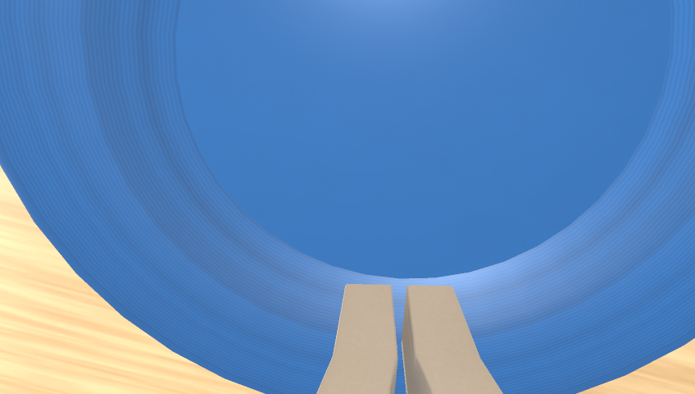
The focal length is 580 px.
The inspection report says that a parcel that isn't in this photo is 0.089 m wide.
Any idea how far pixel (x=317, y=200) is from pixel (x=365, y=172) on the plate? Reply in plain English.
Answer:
It comes to 0.019 m.
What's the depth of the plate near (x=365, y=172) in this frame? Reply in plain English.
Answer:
I'd estimate 0.181 m.
